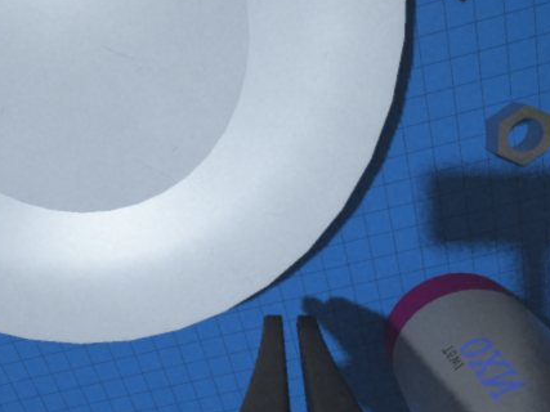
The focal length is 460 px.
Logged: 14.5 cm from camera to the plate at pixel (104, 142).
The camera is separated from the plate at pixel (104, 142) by 14.5 cm.
